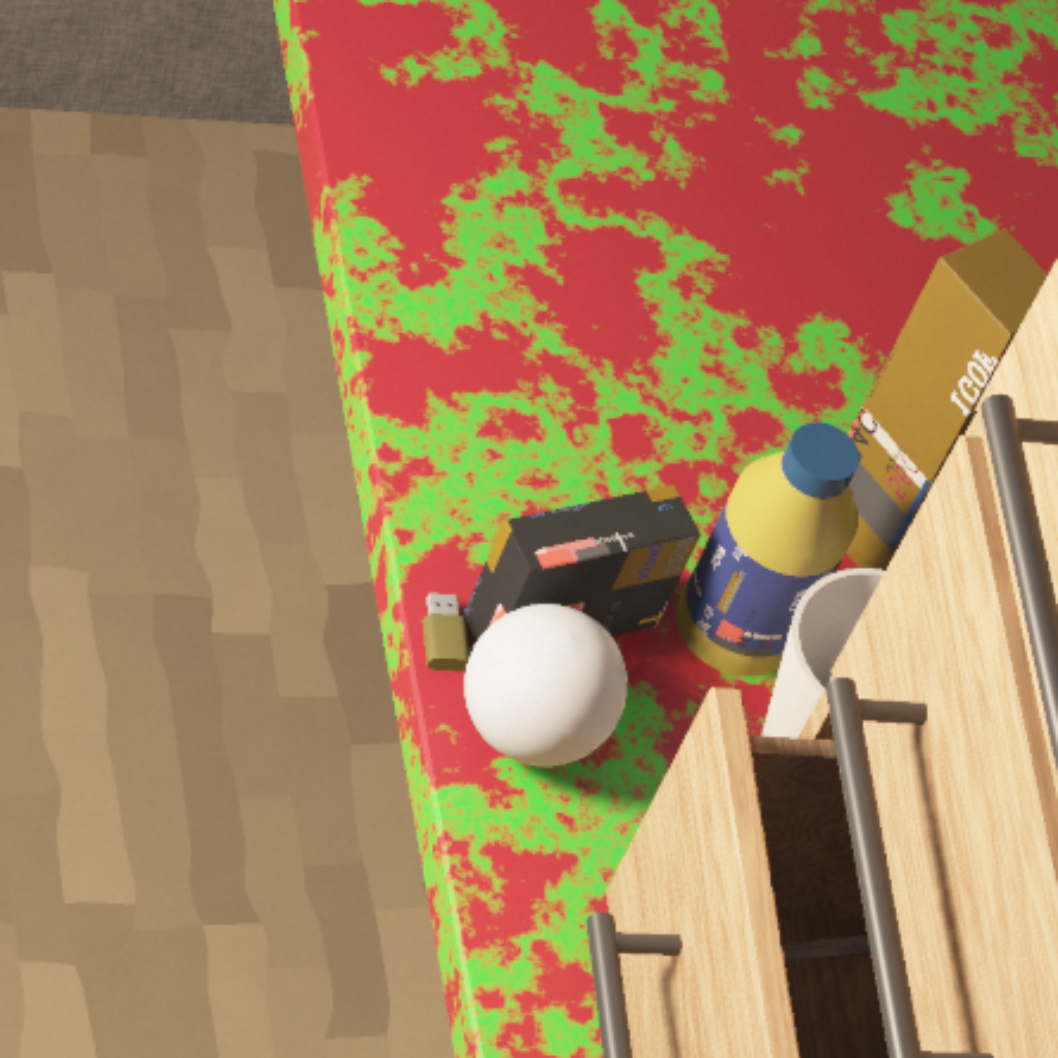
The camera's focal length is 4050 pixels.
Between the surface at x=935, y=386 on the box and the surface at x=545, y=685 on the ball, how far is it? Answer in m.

0.22

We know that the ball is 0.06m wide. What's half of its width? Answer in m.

0.03

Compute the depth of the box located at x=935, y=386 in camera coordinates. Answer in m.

1.57

